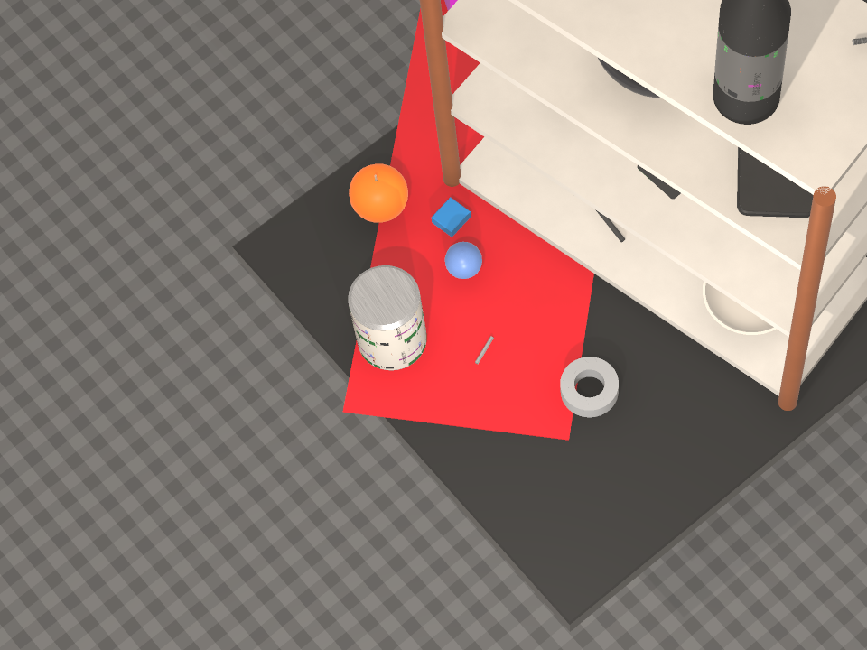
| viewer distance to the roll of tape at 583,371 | 2.49 meters |
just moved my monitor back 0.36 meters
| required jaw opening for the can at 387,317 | 0.07 meters |
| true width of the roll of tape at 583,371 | 0.06 meters |
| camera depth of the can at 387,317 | 2.42 meters |
